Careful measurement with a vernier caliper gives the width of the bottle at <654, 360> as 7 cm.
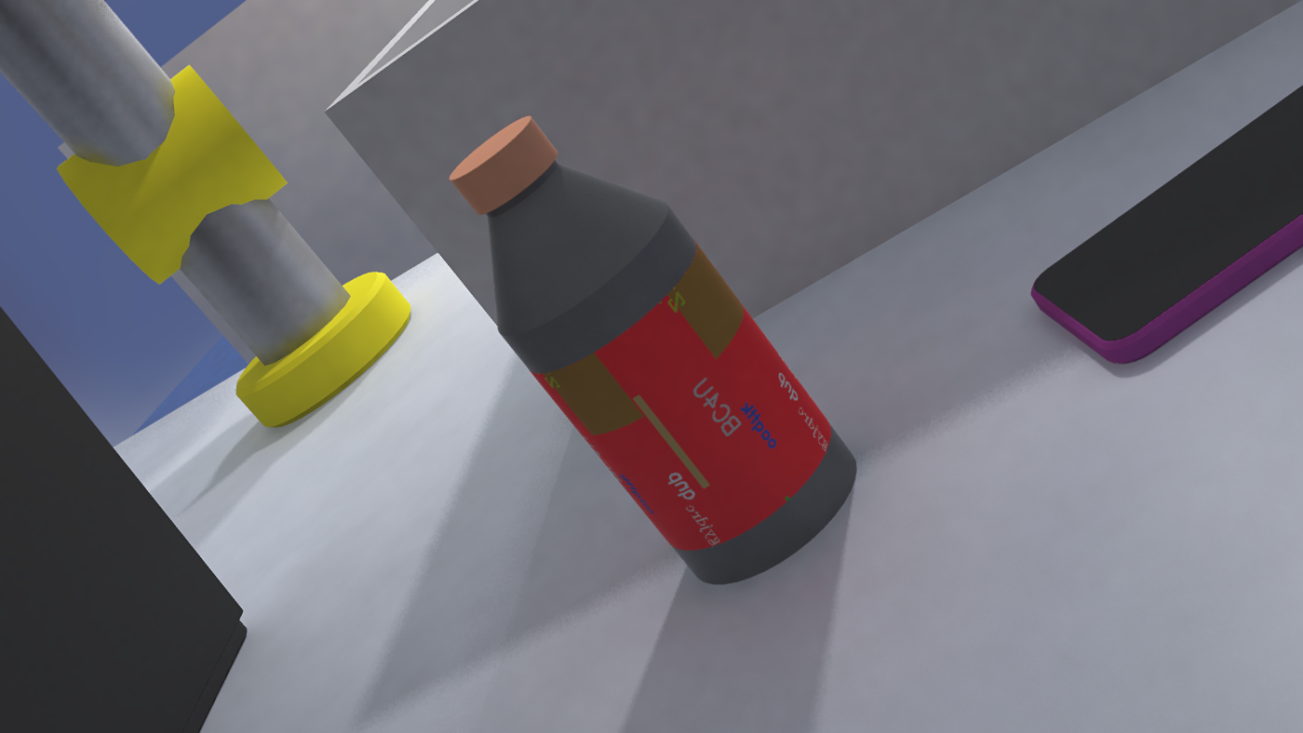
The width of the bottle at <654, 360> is 7 cm.
